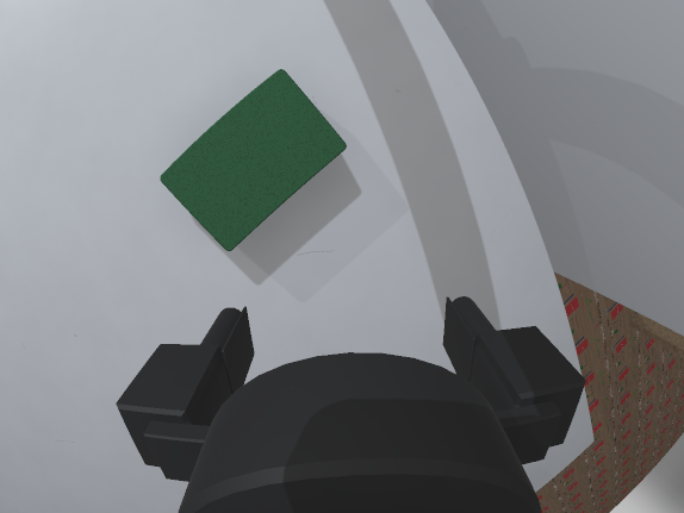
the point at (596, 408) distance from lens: 165.3cm
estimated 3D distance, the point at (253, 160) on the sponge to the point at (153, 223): 9.9cm
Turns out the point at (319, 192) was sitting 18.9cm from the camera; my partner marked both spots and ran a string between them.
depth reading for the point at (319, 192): 18.9cm
